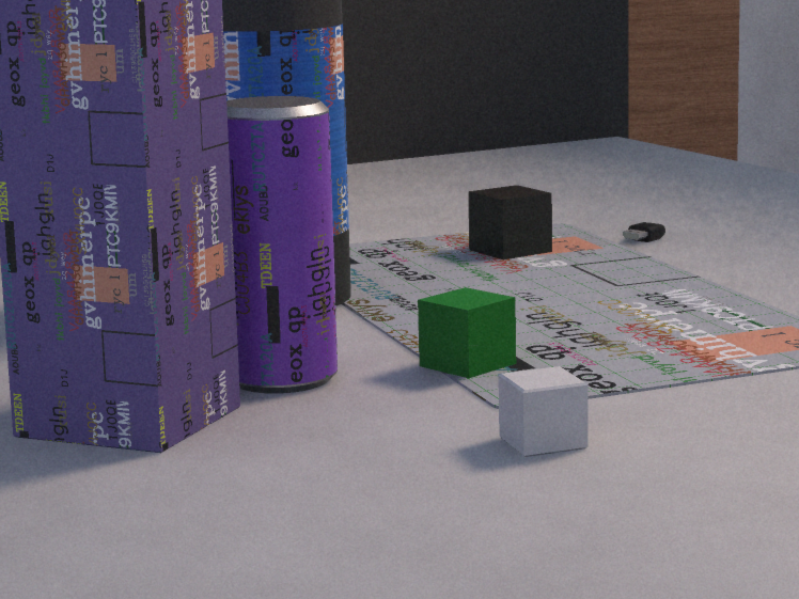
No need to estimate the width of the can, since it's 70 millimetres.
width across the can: 70 millimetres
